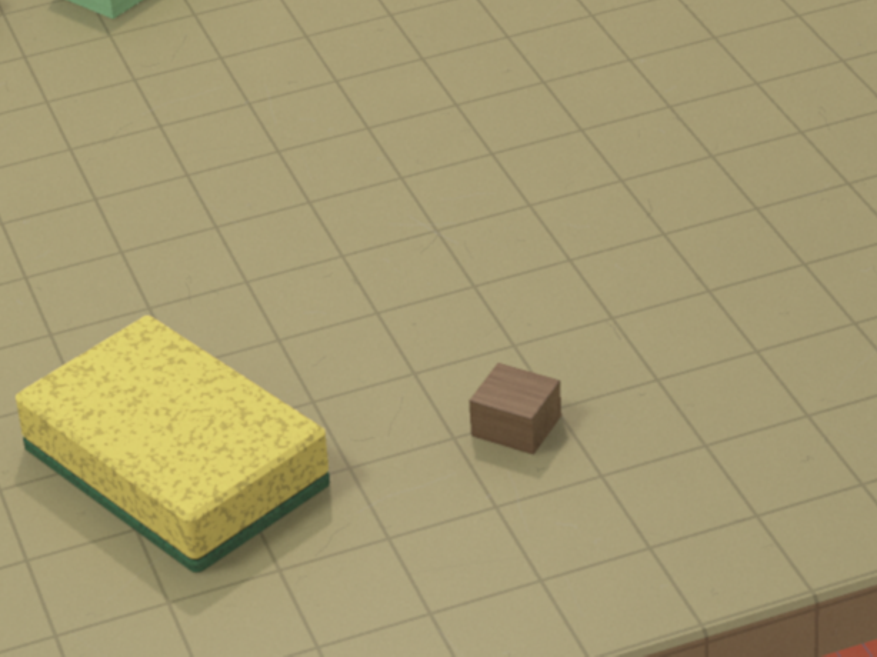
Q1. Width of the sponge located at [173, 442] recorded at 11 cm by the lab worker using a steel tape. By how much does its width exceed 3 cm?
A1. 8 cm

